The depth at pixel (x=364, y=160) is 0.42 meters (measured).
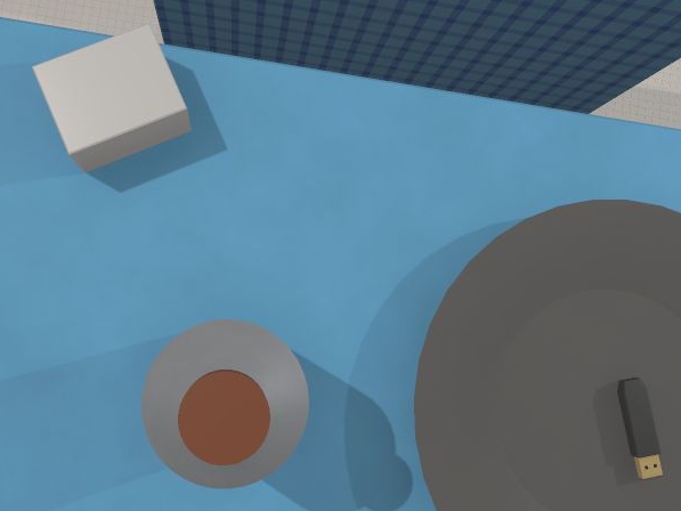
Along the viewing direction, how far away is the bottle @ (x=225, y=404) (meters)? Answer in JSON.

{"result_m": 0.234}

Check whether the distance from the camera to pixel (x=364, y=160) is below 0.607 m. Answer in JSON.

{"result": true}

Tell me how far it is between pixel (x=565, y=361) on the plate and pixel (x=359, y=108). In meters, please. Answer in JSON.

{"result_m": 0.2}

